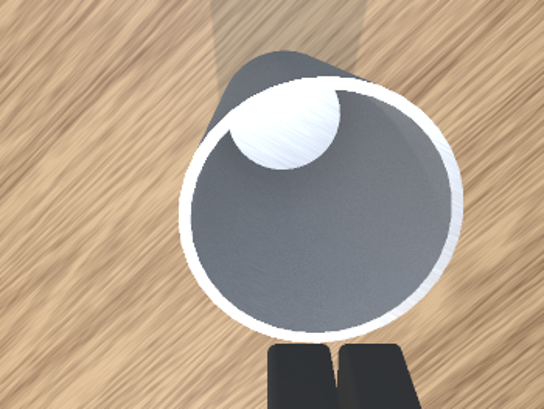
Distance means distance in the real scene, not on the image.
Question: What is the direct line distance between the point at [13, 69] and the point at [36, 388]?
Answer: Roughly 14.5 centimetres.

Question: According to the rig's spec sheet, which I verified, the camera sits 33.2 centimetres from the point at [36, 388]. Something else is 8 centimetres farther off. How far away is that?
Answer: 41.2 centimetres.

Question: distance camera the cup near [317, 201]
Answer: Roughly 26.6 centimetres.

